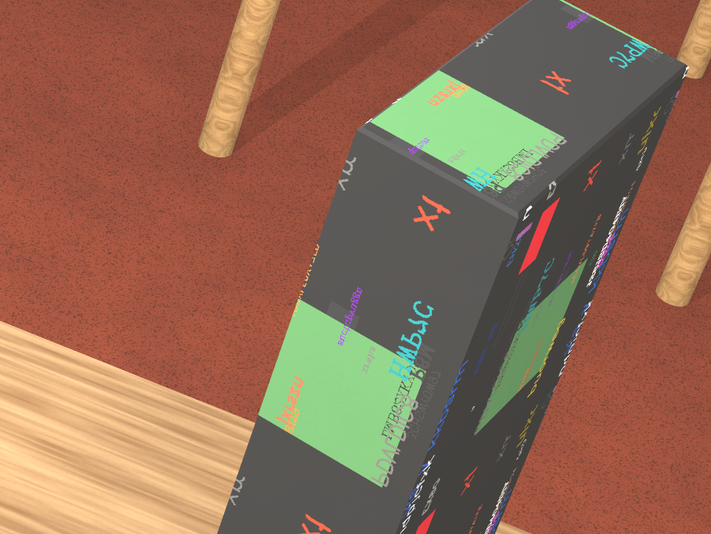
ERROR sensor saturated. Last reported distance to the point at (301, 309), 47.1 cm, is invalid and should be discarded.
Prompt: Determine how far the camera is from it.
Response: 61.7 cm

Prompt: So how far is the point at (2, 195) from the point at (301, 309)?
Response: 154.9 cm

